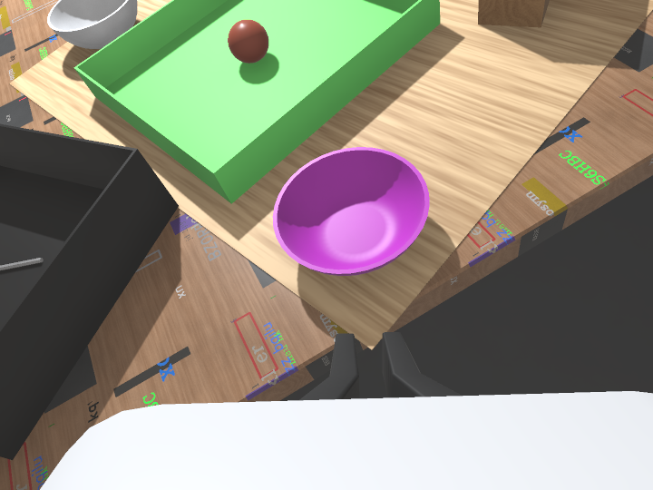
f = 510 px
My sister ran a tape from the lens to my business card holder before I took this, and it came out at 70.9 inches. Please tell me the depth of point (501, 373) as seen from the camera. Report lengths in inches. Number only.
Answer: 38.6
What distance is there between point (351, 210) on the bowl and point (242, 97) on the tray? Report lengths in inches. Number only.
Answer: 7.1
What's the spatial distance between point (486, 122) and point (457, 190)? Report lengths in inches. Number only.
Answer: 2.8
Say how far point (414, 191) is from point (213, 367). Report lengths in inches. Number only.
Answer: 7
